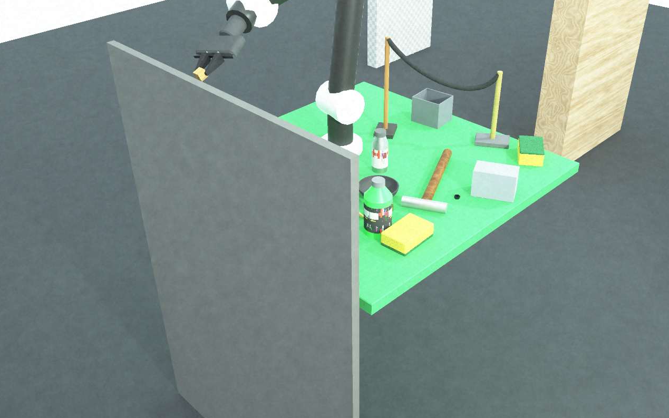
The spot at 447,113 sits 2.09 m from the camera.
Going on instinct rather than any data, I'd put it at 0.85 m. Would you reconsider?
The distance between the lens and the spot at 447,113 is 2.09 m.
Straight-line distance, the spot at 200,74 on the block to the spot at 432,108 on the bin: 0.74 m.
